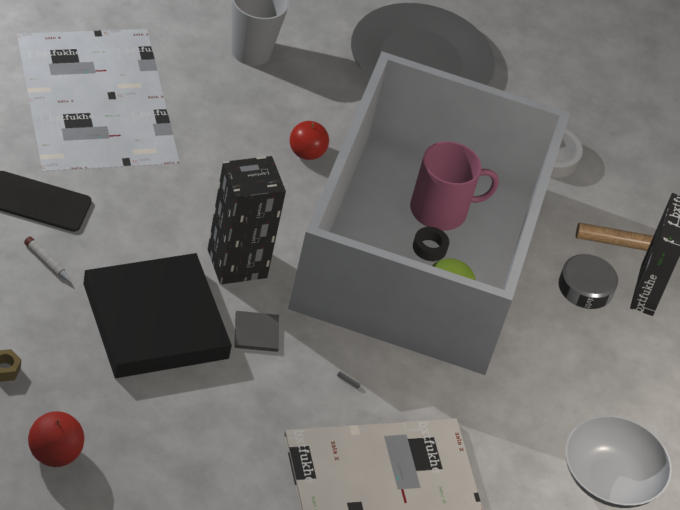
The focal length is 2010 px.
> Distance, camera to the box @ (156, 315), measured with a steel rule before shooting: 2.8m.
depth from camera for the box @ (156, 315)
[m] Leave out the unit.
2.8
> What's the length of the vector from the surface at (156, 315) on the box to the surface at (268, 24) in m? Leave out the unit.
0.6
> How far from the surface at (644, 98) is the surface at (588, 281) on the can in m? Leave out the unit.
0.5
